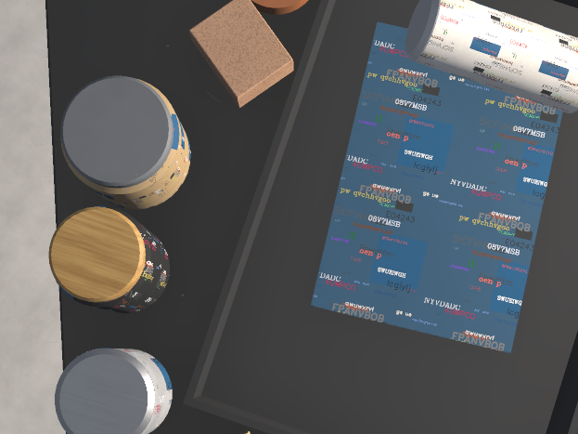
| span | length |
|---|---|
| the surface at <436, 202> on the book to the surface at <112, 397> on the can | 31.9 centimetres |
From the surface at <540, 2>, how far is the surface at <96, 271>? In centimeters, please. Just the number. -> 45.8
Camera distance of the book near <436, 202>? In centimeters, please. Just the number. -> 106.5
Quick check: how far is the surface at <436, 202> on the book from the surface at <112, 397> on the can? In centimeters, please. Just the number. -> 31.9
